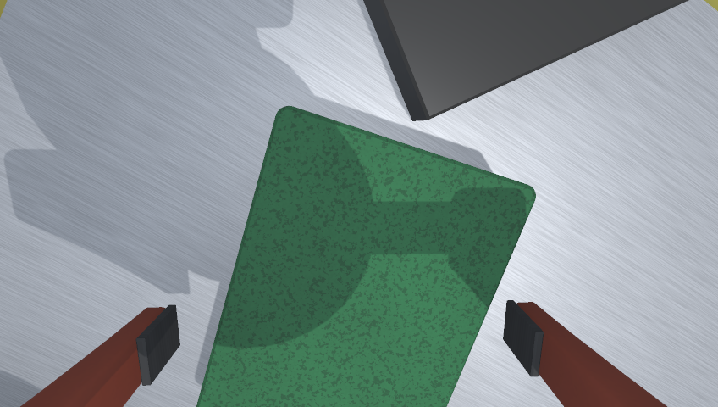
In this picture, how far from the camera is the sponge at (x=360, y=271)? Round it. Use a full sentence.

Relative to the camera, the sponge at (x=360, y=271) sits at a depth of 4 inches.

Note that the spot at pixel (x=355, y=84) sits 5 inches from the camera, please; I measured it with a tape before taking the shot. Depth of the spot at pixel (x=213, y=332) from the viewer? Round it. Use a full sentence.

The spot at pixel (x=213, y=332) has a depth from the camera of 6 inches.

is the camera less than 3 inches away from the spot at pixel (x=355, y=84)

No

